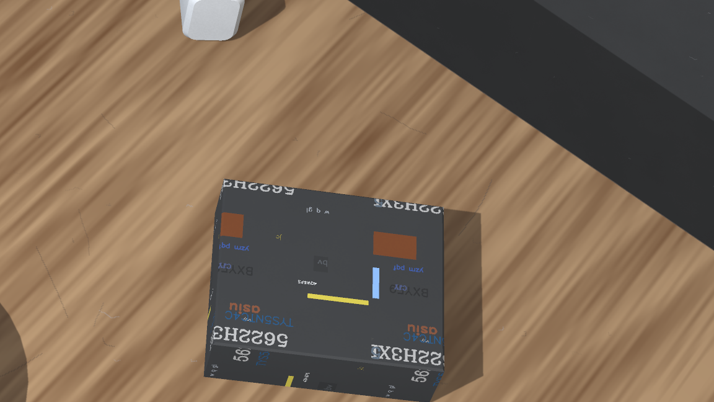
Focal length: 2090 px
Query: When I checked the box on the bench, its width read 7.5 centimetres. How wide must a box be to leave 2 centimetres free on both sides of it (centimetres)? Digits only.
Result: 11.5
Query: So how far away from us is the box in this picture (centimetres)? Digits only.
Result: 66.6
